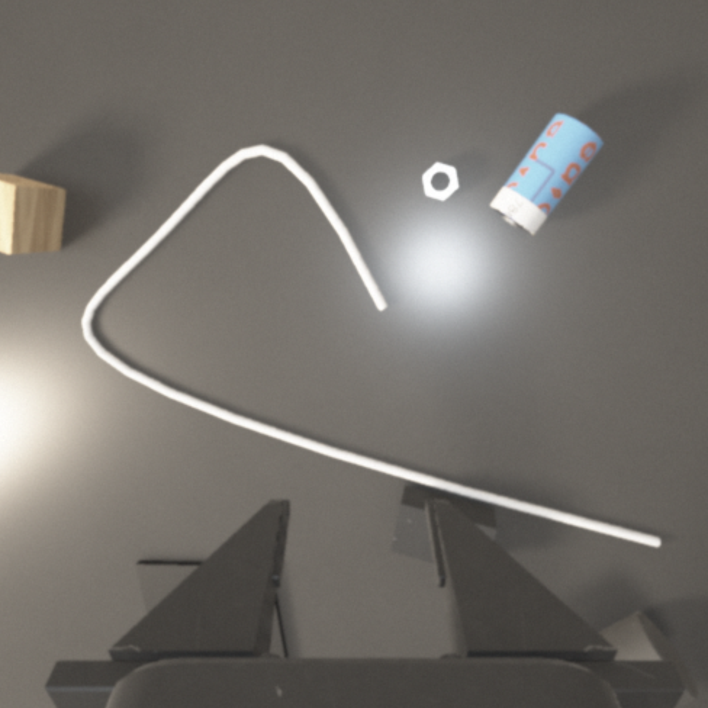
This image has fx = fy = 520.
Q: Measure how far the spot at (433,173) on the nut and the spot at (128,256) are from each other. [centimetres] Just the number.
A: 19.4
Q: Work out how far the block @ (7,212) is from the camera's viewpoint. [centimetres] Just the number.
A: 29.2
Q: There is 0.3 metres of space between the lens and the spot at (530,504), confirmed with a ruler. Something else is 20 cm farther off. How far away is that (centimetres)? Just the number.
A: 50
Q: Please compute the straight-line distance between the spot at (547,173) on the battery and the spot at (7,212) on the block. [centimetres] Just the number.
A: 28.1
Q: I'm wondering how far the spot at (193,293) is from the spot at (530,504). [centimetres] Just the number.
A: 23.1
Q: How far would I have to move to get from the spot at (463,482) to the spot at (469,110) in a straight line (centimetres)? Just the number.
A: 20.1
